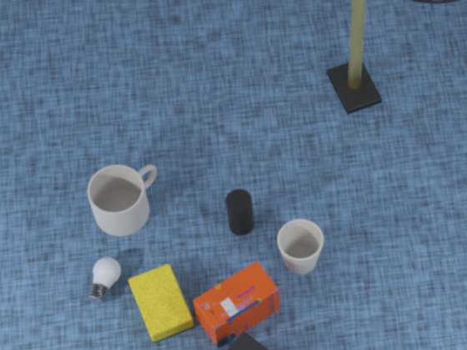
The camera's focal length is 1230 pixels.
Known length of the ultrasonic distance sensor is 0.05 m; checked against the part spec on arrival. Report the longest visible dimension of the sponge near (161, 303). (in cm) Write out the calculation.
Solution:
Distance from the camera ~ 192.6 cm
Edges: (149, 271), (174, 335)
Span in the image = sqrt((174 - 149)**2 + (335 - 271)**2) = 69 px
Actual span = distance from the camera * span in the image / focal length = 192.6 * 69 / 1230 = 10.8 cm
